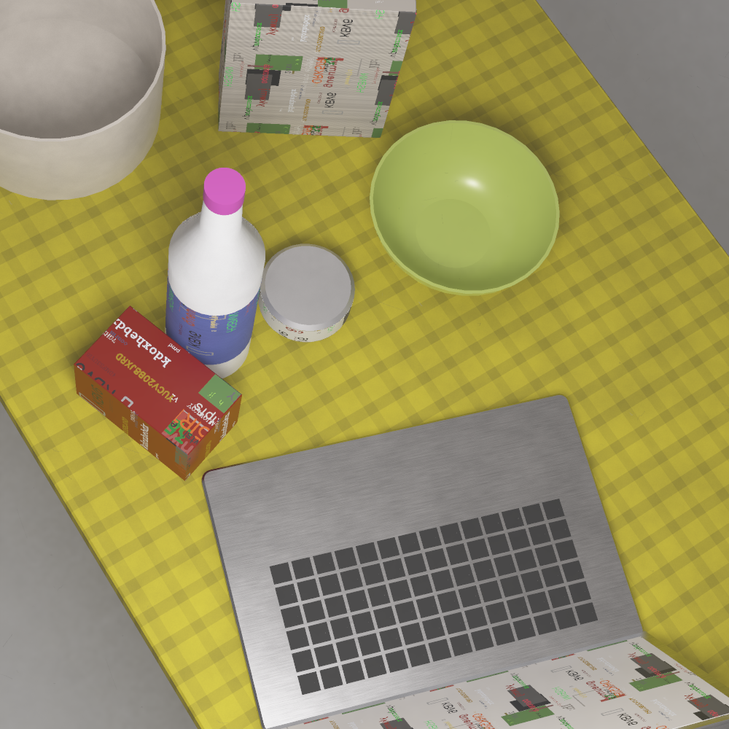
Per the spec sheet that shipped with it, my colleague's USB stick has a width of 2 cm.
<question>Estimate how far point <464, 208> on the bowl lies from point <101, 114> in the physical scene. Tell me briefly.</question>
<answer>It's about 35 cm.</answer>
